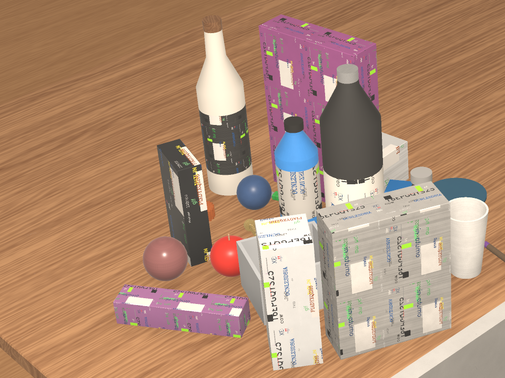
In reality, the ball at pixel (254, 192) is 0.06 meters wide.
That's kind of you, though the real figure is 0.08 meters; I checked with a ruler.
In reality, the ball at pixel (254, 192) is 0.08 meters wide.
